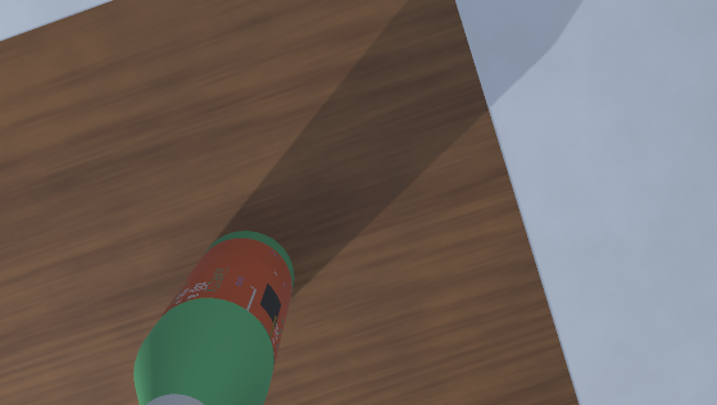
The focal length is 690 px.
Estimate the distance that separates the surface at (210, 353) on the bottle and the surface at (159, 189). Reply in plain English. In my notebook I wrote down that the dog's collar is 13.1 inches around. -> approx 6.1 inches
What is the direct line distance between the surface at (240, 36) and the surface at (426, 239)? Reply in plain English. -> Somewhere around 6.1 inches.
